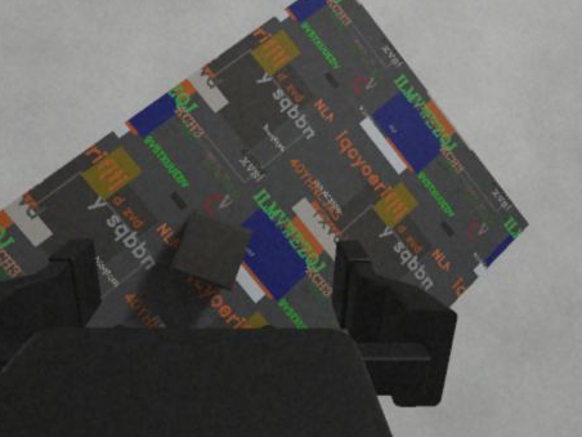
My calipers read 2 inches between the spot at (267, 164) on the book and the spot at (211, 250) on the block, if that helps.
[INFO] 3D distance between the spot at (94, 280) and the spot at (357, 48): 6 inches
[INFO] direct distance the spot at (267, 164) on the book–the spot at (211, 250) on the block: 2 inches
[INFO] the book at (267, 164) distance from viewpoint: 7 inches
